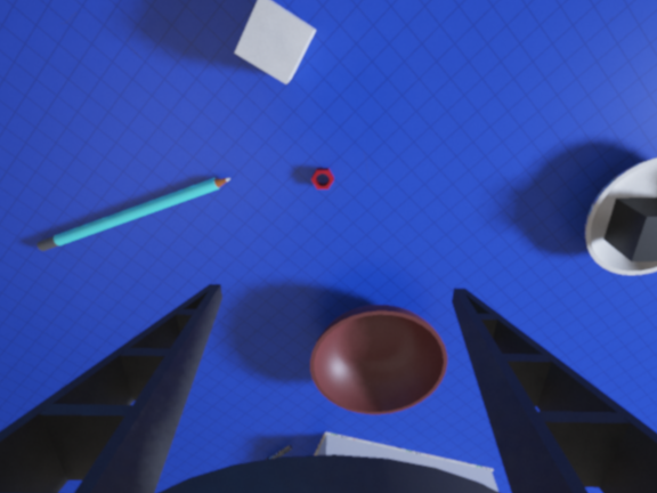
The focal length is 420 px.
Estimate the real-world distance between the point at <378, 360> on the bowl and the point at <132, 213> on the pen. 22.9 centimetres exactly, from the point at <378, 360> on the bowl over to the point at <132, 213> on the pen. 22.9 centimetres.
